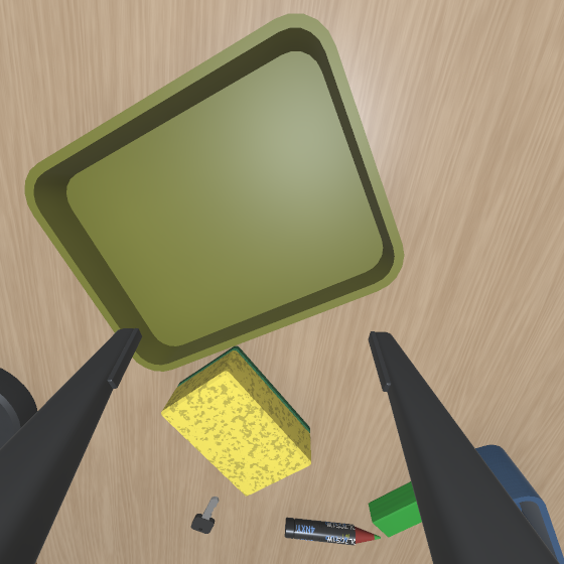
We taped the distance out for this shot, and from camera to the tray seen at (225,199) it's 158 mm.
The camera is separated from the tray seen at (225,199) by 158 mm.
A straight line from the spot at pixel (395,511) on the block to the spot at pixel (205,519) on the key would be 156 mm long.
